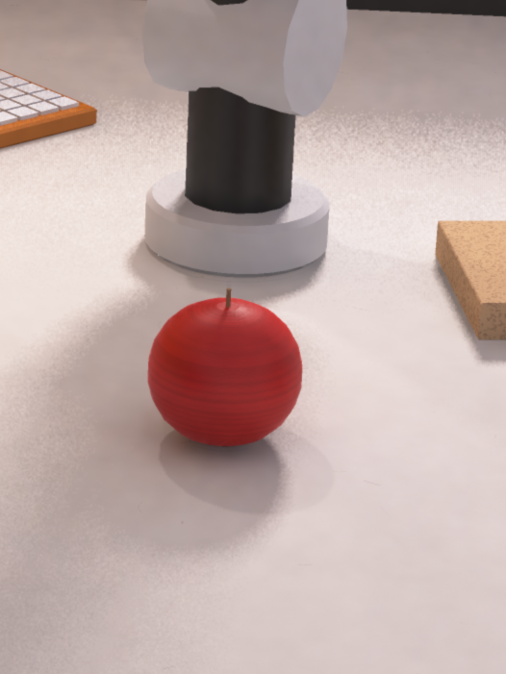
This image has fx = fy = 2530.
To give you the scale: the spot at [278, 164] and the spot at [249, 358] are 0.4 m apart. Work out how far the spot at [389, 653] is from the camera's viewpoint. 1.62 m
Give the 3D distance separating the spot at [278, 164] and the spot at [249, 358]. 0.4 m
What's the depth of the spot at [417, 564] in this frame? 1.73 m
